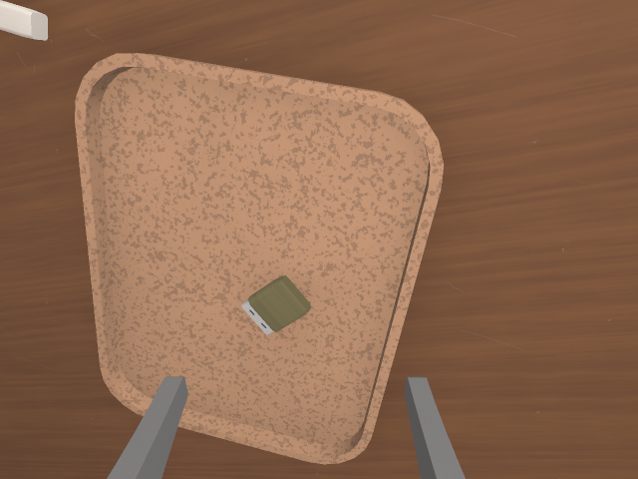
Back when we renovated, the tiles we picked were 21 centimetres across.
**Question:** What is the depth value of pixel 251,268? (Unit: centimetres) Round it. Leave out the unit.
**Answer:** 25

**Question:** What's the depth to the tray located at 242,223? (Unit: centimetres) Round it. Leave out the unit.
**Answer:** 24

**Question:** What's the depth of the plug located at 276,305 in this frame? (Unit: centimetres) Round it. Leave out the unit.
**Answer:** 25

